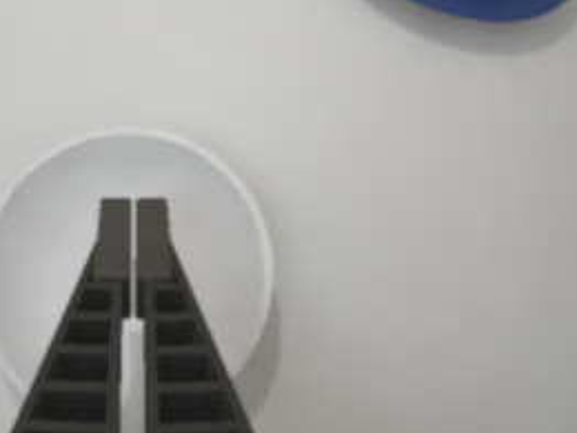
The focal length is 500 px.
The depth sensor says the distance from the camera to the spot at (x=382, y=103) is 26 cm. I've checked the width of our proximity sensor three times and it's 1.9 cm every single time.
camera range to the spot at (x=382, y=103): 26 cm
